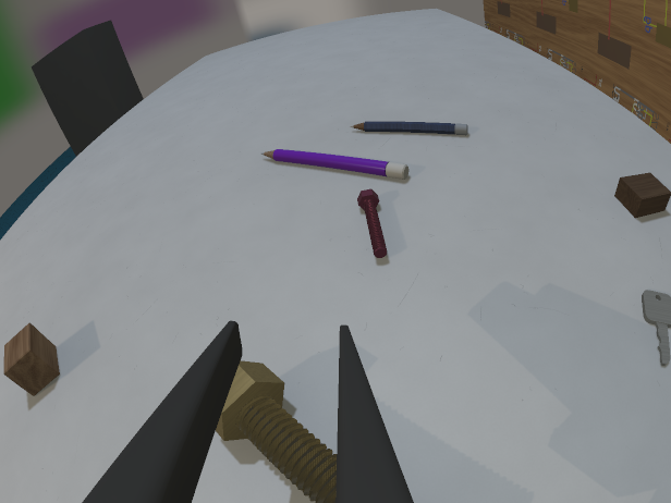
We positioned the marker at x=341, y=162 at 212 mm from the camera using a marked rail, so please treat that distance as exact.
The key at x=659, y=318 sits 96 mm from the camera.
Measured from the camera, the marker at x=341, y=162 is 212 mm away.
